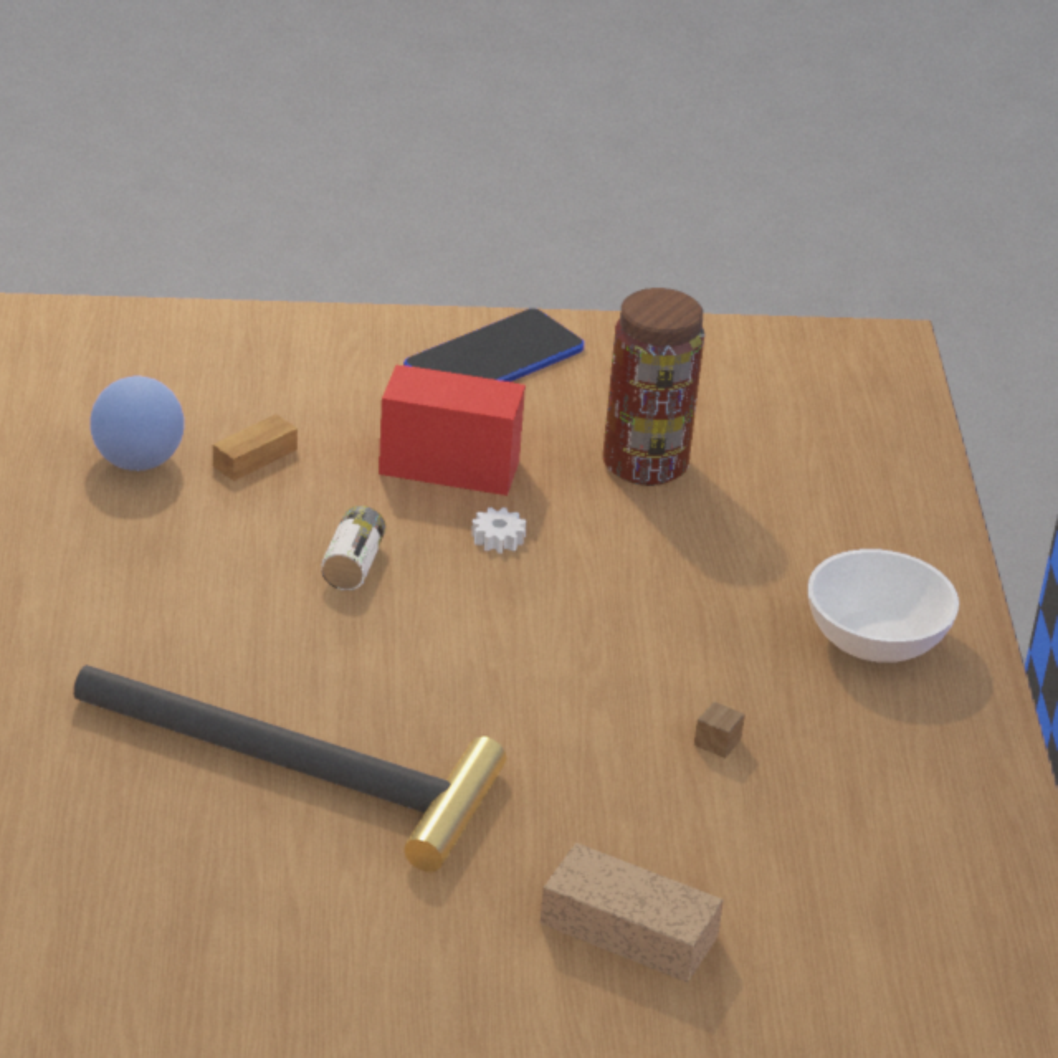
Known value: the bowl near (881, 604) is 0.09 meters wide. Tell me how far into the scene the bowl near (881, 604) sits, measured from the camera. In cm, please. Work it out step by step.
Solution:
True size = 9.0 cm (from the question)
Endpoints: (810, 605), (957, 605)
Size in the image = 957 - 810 = 147 px
Focal length ~ 2920 px
Distance = focal length * true size / size in the image = 2920 * 9.0 / 147 = 178.8 cm
